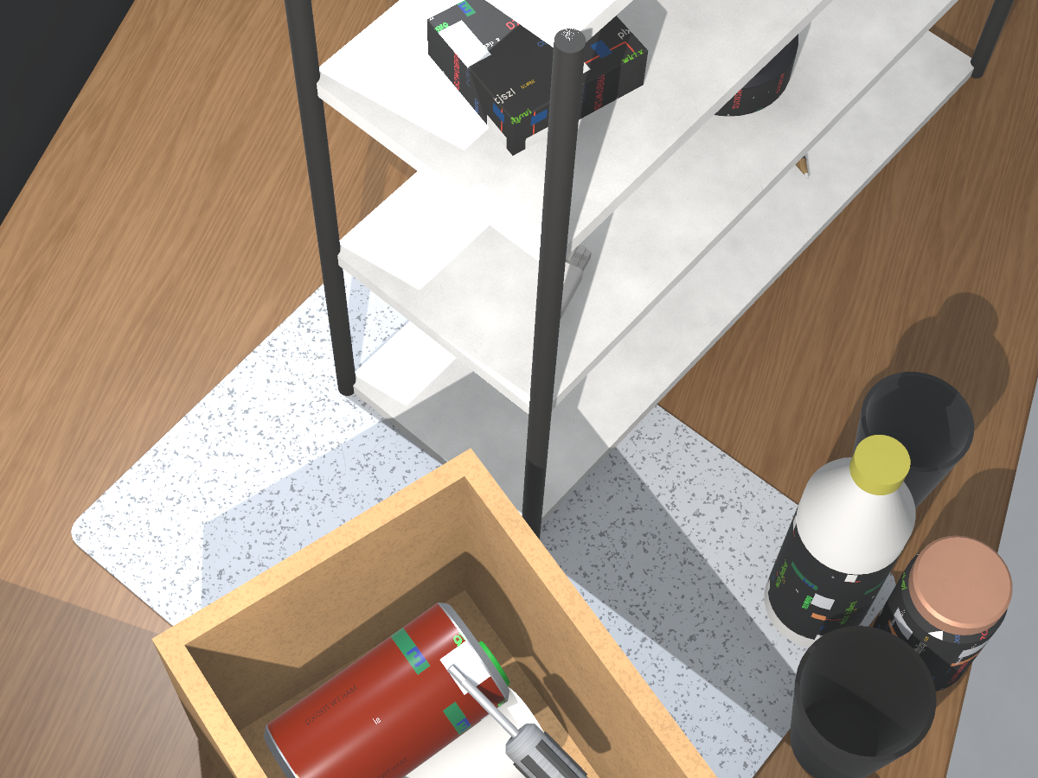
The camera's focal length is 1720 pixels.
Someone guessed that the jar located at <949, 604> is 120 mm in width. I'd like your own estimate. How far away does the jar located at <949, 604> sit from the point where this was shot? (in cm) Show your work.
Real span ~ 6.1 cm
Edges: (903, 573), (989, 638)
Span in pixels = sqrt((989 - 903)**2 + (638 - 573)**2) = 108 px
Distance from the camera = focal length * real span / span in pixels = 1720 * 6.1 / 108 = 97.1 cm
